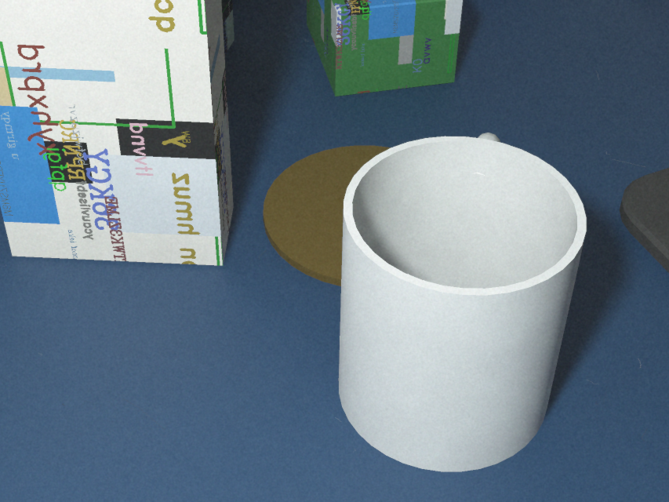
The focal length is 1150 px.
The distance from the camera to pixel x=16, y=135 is 0.454 meters.
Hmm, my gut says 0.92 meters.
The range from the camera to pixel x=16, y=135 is 0.454 meters.
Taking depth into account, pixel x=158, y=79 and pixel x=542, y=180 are 0.148 meters apart.
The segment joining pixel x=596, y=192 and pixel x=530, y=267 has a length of 0.119 meters.
